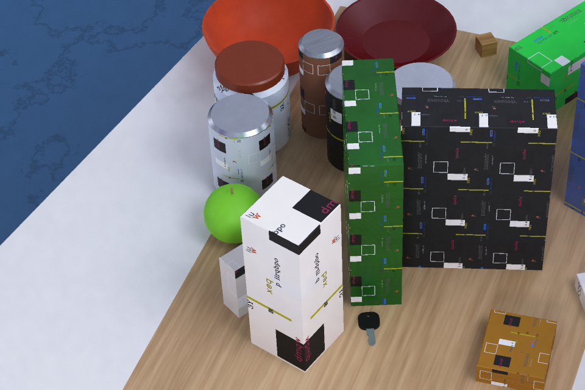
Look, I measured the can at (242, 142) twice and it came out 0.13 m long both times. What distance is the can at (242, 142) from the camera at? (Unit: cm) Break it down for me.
Real size ≈ 13.0 cm (your figure)
Edge pixels: (238, 93), (244, 185)
Size in the image = √((244 − 238)² + (185 − 93)²) = 92 px
Focal length ≈ 1580 px
Depth = focal length × real size / size in the image = 1580 × 13.0 / 92 = 223.3 cm
